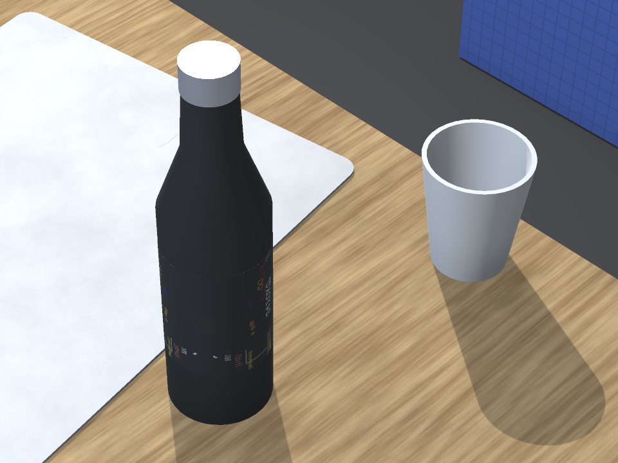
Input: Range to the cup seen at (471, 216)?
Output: 958 mm
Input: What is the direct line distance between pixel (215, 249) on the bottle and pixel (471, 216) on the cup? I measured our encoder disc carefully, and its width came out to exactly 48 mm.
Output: 192 mm
